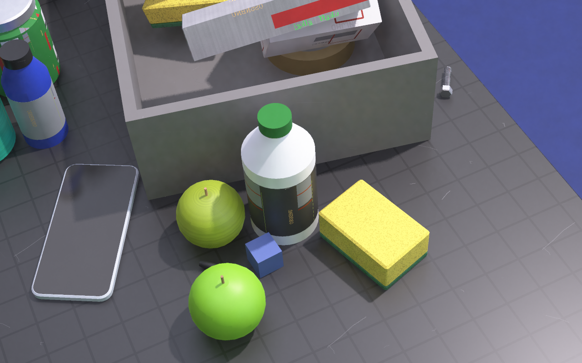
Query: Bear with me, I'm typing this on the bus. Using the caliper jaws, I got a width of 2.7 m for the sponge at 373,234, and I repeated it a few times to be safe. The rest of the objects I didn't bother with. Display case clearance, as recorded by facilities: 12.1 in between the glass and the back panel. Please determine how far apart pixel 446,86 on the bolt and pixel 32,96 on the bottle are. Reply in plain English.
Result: Just about 17.1 in.
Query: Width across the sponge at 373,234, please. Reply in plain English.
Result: About 2.7 in, going by the photo. Is 2.7 m a typo?
